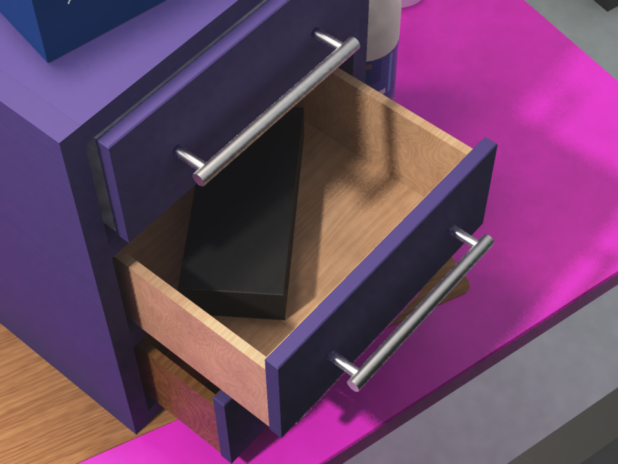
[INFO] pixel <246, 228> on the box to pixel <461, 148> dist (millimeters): 181
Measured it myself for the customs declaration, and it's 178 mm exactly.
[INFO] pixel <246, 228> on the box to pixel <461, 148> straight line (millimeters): 178
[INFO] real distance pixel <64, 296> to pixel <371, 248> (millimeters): 246
